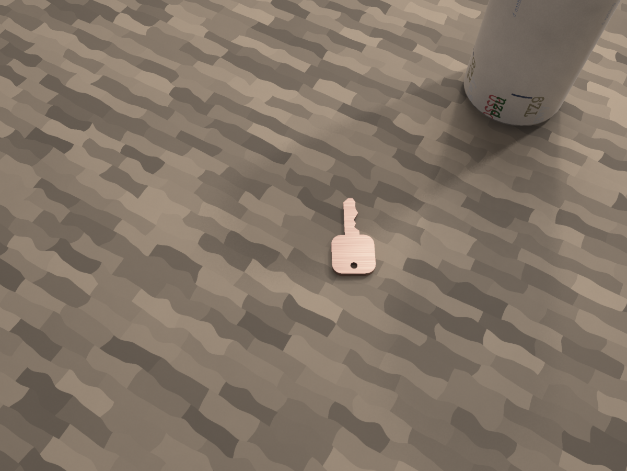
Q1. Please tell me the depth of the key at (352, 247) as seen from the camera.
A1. 318mm

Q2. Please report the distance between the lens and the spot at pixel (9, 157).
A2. 353mm

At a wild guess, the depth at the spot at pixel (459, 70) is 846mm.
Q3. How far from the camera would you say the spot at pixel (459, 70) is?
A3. 389mm

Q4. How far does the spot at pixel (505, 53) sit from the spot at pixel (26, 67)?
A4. 320mm

